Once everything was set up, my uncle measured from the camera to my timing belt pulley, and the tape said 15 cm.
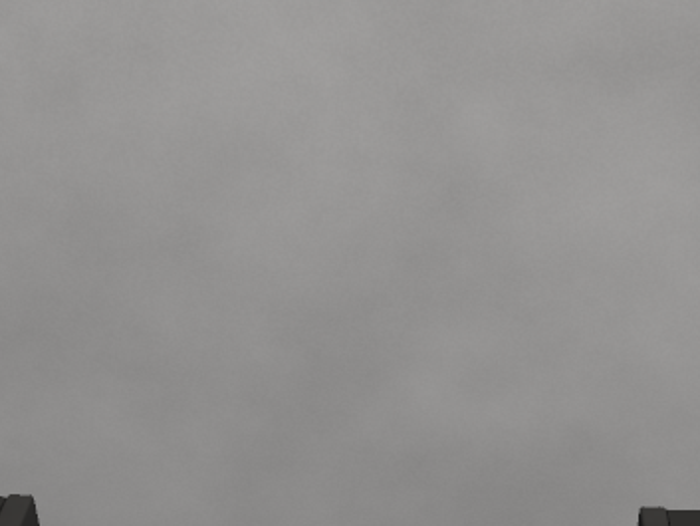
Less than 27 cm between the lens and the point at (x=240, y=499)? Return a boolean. False
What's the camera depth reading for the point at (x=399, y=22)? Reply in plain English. It's about 25 cm away.
